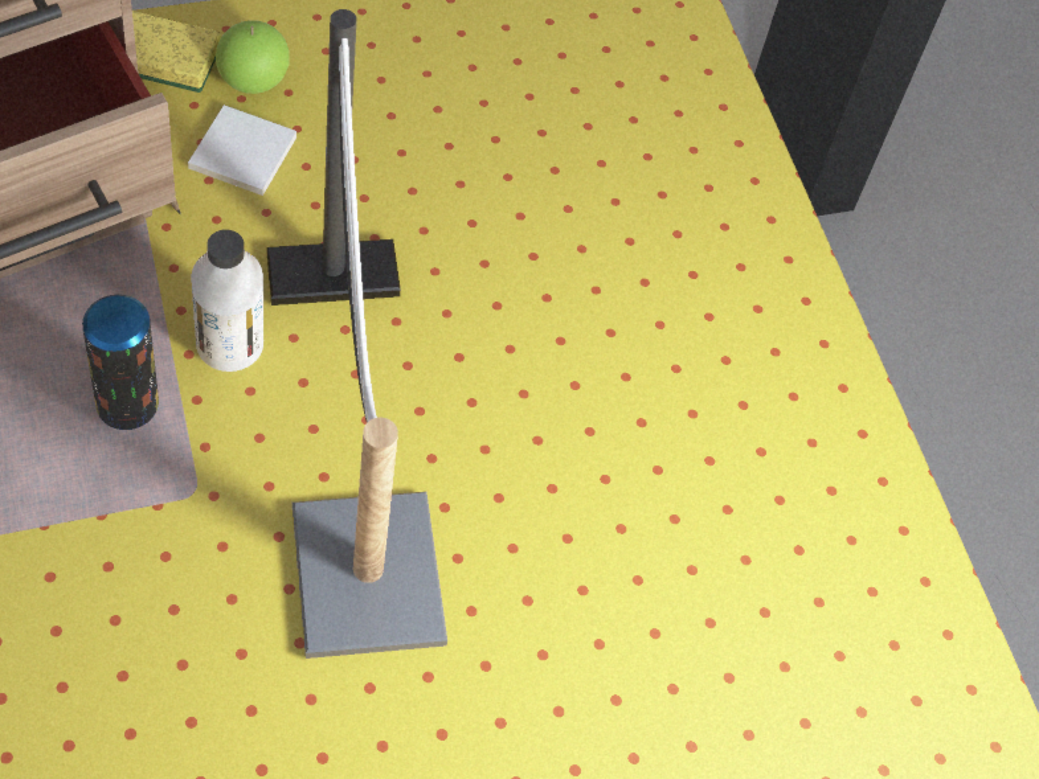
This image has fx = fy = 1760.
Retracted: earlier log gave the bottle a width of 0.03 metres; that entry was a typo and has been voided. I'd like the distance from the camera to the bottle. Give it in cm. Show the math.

True span ≈ 5.6 cm
Opposite edges: (194, 302), (262, 298)
Apparent span = √((262 − 194)² + (302 − 298)²) = 68 px
Distance = focal length × true span / apparent span = 1760 × 5.6 / 68 = 144.9 cm
